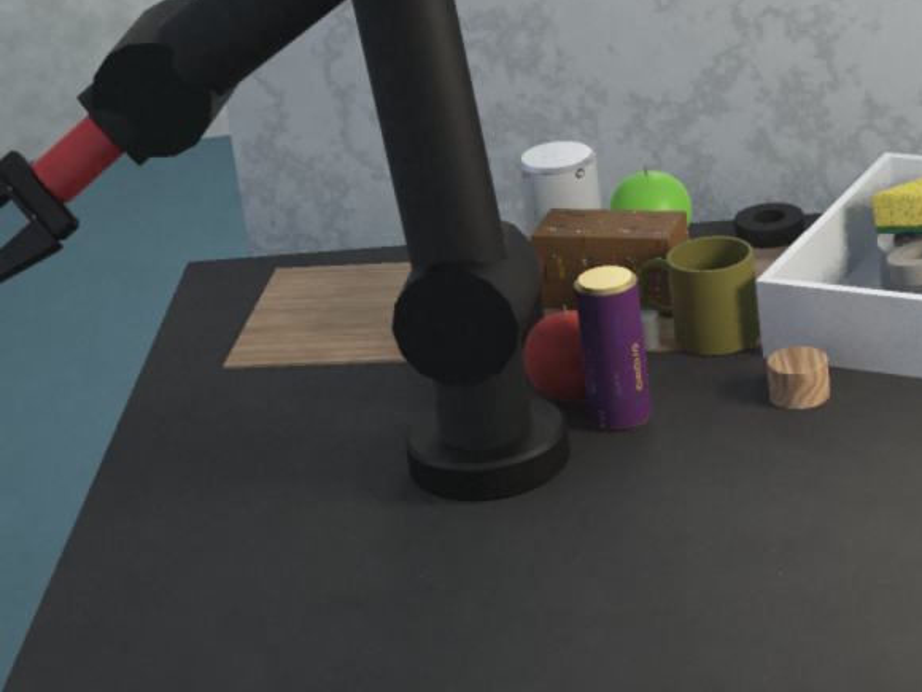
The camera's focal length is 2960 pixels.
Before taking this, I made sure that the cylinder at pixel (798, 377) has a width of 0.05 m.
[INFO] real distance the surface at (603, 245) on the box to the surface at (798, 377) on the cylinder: 0.29 m
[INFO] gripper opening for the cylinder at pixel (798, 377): 0.05 m
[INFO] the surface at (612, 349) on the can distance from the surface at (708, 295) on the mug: 0.15 m
